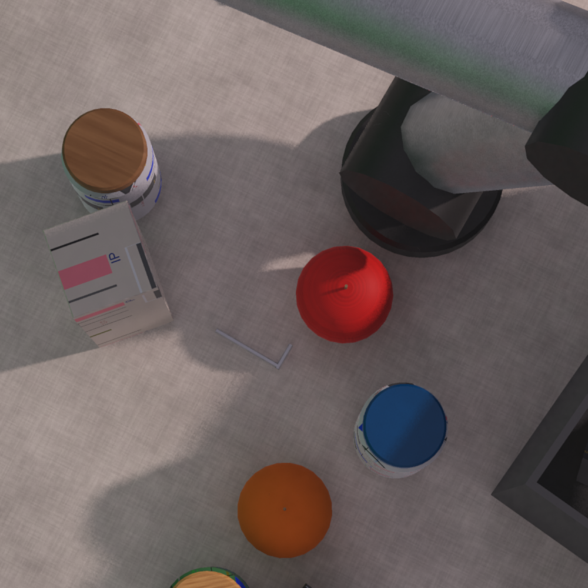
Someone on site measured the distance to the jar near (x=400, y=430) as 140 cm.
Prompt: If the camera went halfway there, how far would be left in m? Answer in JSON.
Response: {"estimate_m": 0.7}

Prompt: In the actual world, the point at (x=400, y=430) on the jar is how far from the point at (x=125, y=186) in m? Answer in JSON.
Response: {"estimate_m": 0.3}

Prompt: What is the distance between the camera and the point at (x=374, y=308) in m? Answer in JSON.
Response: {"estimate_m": 1.48}

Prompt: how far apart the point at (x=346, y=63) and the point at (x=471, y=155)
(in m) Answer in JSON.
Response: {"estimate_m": 0.35}

